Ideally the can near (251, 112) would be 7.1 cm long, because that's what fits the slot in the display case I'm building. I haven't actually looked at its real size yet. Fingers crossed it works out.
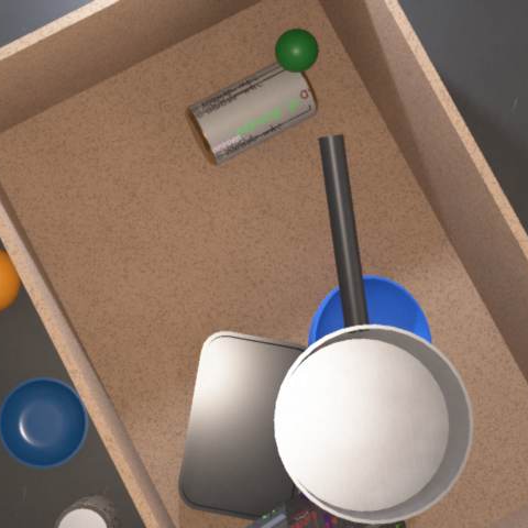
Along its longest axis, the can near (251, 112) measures 12.6 cm.
